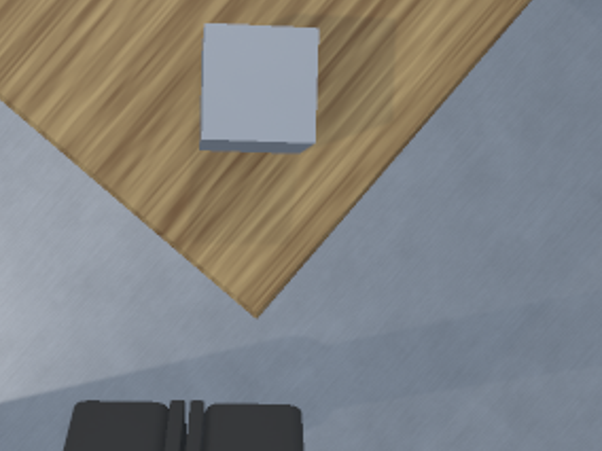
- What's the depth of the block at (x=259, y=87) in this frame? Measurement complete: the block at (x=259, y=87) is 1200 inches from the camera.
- Roughly 11.1 inches. The 1200 inches figure must have the wrong number or unit.
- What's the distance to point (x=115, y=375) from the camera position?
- 41.3 inches
